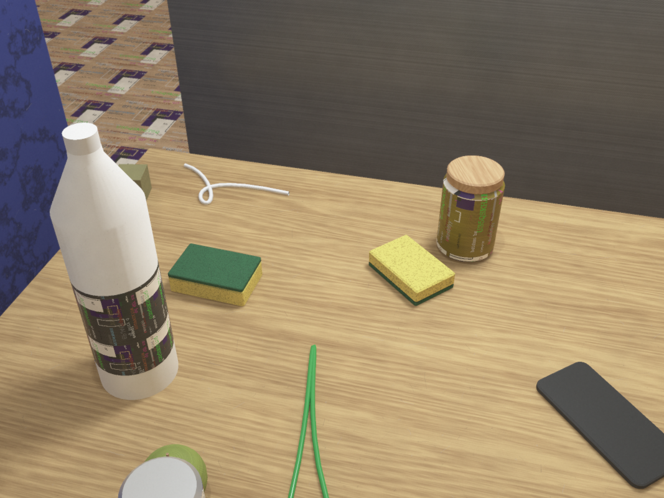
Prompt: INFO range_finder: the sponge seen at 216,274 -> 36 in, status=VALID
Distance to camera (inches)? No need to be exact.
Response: Depth: 36 in.

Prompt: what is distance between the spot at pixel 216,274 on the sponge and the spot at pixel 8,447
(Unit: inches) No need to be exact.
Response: It comes to 12 in.

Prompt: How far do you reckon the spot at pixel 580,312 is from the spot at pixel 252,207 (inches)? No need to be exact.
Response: I get 19 in.

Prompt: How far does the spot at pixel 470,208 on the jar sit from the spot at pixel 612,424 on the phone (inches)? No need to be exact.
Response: I get 12 in.

